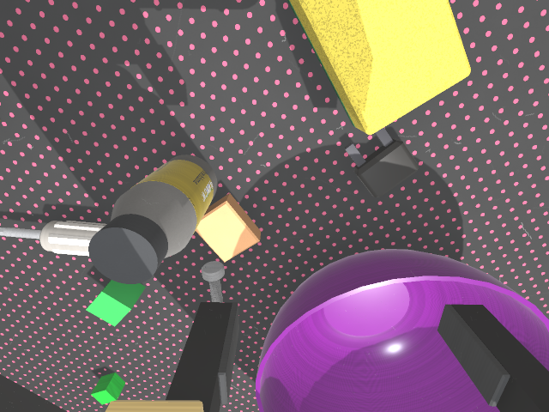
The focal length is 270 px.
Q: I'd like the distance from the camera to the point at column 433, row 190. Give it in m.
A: roughly 0.213 m
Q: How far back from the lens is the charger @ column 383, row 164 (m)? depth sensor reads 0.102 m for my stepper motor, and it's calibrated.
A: roughly 0.19 m
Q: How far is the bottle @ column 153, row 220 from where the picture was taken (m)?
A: roughly 0.13 m
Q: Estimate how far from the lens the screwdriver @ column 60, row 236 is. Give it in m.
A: roughly 0.206 m
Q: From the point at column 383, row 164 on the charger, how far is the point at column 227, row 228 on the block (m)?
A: roughly 0.122 m
